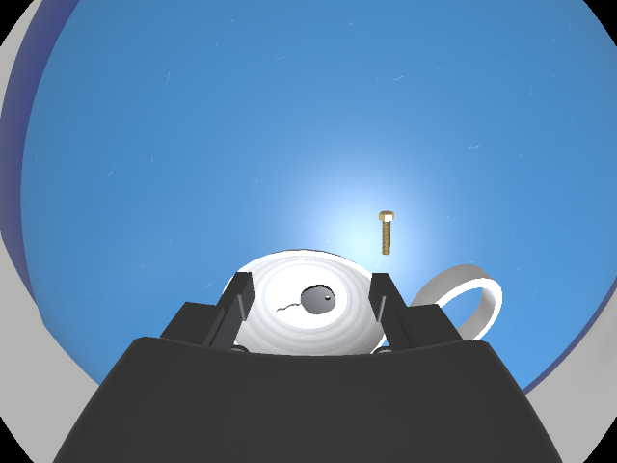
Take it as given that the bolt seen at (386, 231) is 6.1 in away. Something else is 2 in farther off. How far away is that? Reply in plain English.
It works out to 8.1 in.
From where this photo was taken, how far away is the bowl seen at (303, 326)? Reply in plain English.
7.6 in from the camera.
